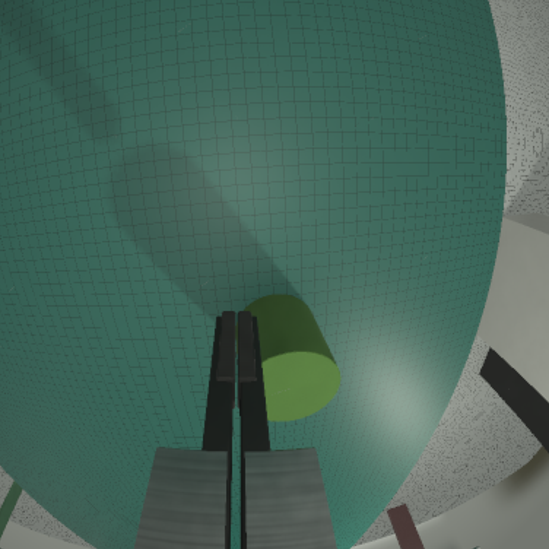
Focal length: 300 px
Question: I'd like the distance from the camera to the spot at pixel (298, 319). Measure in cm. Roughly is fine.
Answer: 17

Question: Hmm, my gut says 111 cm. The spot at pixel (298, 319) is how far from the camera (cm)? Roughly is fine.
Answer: 17

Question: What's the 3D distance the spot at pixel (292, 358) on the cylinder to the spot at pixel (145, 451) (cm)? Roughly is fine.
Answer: 22

